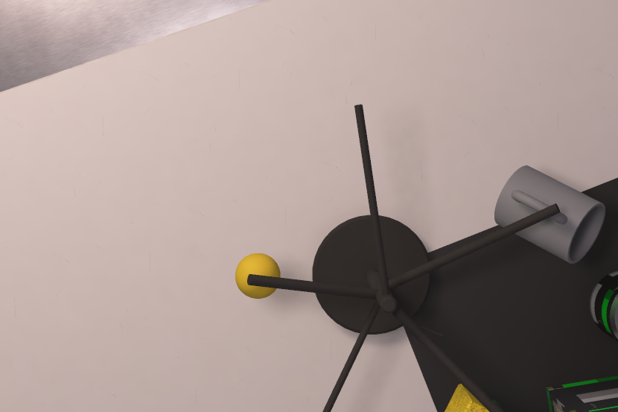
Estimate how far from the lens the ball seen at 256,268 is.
Approximately 1.41 m
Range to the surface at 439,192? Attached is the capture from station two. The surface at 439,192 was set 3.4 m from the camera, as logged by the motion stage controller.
3.4 m
